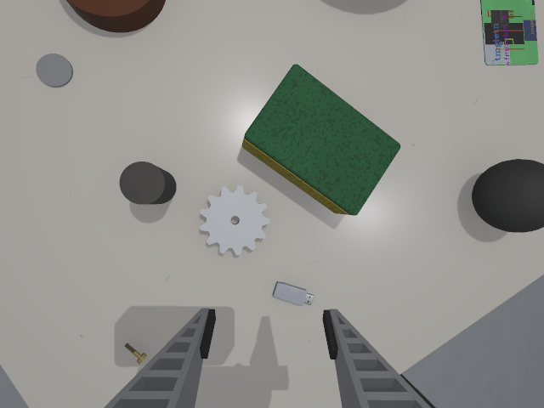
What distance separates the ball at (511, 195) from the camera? 21.1 centimetres
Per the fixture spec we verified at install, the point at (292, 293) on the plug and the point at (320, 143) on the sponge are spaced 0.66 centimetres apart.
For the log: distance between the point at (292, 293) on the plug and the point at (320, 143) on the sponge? I think there's been a mix-up: it looks like 11.4 centimetres, not 0.66 centimetres.
